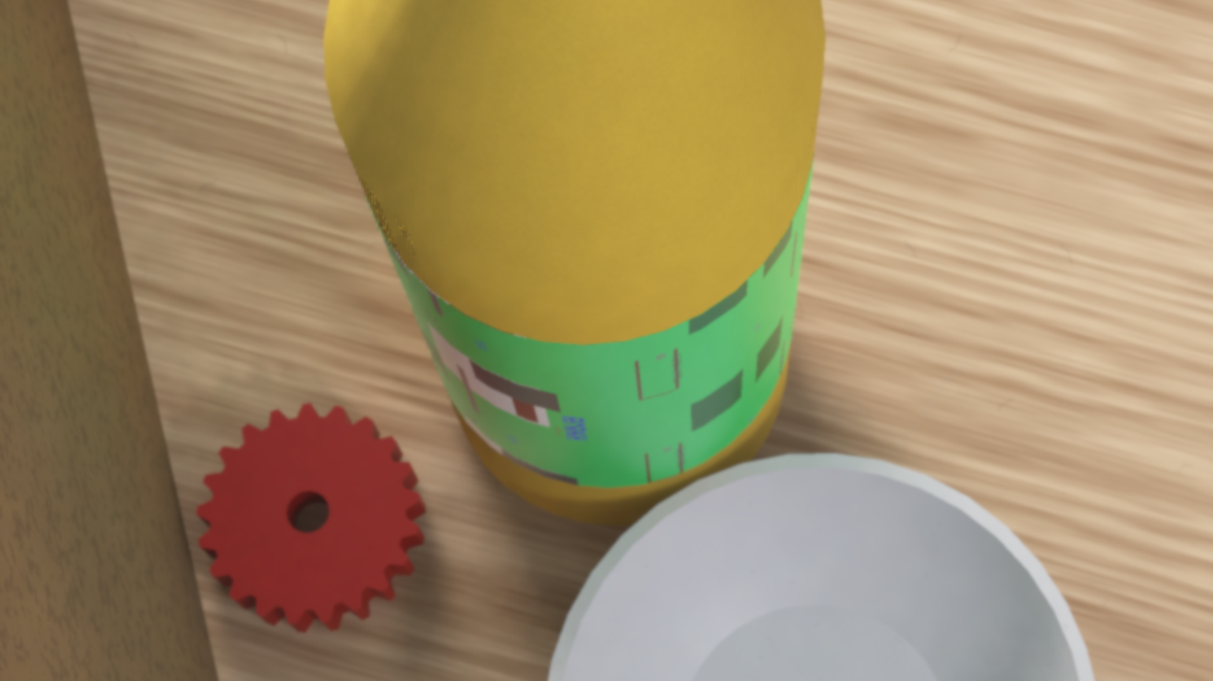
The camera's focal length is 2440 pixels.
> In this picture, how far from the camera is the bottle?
around 0.329 m
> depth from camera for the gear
around 0.518 m
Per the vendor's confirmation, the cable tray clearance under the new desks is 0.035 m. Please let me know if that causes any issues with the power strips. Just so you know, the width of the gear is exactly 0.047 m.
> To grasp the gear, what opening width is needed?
0.047 m
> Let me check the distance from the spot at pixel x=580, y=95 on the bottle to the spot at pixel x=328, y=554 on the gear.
around 0.216 m
